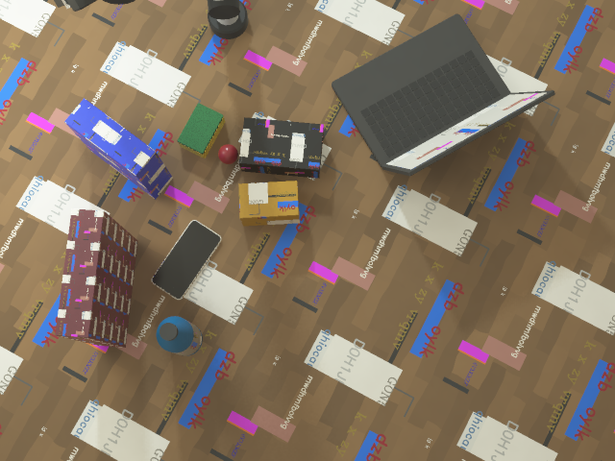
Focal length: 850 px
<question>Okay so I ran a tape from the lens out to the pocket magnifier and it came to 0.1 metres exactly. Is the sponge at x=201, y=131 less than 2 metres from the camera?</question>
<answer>yes</answer>
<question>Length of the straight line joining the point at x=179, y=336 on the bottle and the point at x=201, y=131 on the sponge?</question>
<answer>0.44 metres</answer>
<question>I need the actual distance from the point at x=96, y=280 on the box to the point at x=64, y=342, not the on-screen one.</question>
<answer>0.31 metres</answer>
